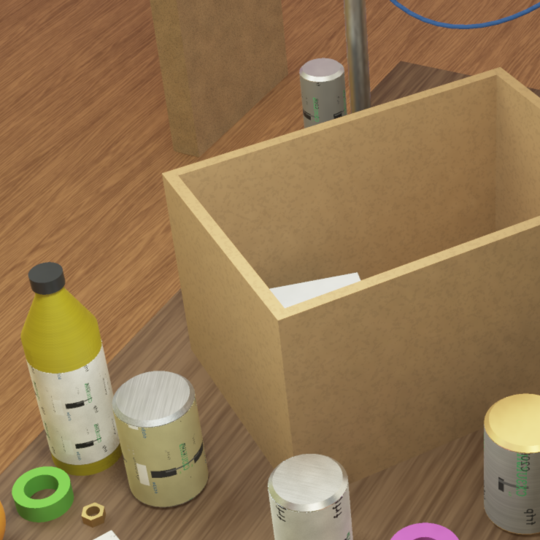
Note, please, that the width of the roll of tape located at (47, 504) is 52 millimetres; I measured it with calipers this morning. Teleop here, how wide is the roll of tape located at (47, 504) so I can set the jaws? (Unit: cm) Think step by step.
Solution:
Real size ≈ 5.2 cm (from the question)
No estimate is needed, so the answer is 5.2 cm.
